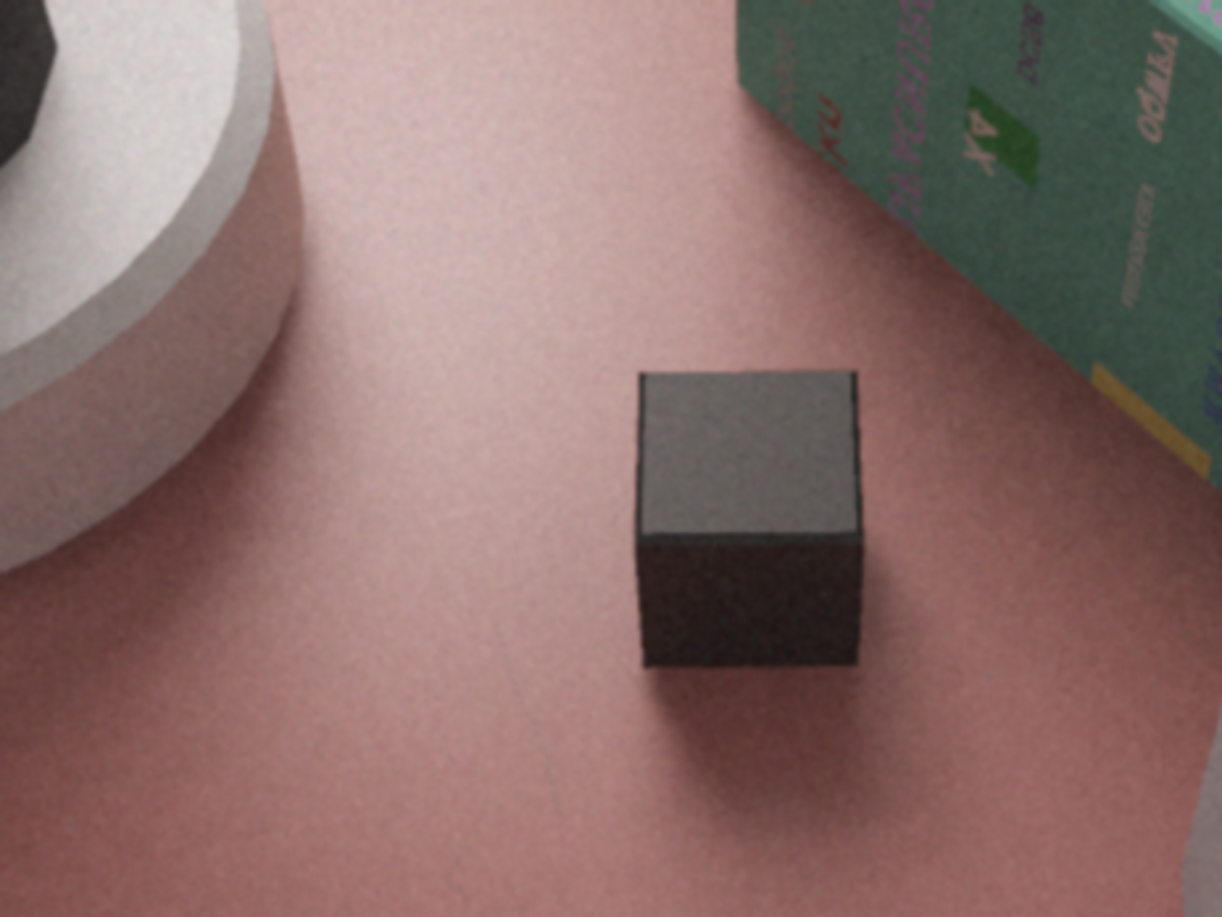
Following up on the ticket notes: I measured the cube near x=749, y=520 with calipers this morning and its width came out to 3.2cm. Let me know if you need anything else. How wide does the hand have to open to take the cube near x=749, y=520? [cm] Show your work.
True size = 3.2 cm (from the question)
There's nothing to calculate: the width is 3.2 cm.
